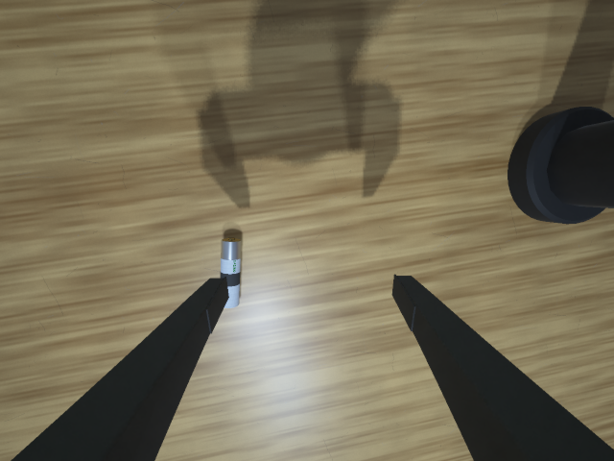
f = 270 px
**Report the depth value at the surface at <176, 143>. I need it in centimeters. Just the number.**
19.1

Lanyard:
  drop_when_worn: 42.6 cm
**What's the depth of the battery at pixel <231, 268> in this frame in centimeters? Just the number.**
19.4

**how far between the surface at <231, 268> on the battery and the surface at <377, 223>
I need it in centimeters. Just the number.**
11.8

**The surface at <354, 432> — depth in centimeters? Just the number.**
24.3

